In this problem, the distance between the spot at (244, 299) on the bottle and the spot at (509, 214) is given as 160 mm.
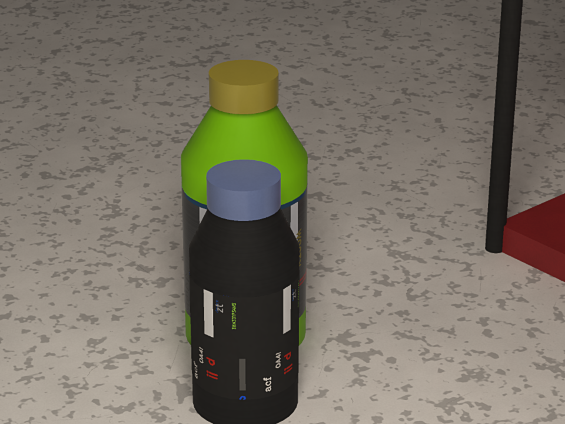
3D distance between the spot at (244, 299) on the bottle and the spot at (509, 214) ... 160 mm
